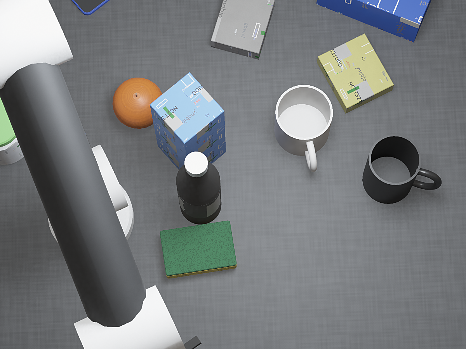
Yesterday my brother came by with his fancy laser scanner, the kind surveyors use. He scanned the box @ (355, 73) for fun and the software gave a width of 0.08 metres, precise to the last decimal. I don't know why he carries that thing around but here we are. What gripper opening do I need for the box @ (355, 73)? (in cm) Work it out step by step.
Actual size ≈ 8.0 cm (as stated)
There's nothing to calculate: the width is 8.0 cm.
